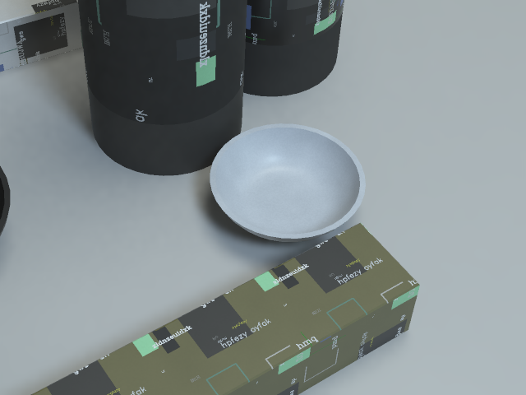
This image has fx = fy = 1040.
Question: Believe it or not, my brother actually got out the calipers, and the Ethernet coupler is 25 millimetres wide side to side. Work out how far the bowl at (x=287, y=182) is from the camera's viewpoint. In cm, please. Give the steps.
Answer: True size ≈ 8.3 cm
Opposite edges: (210, 182), (365, 182)
Apparent size = 365 − 210 = 155 px
Distance from the camera = focal length × true size / apparent size = 1040 × 8.3 / 155 = 55.7 cm
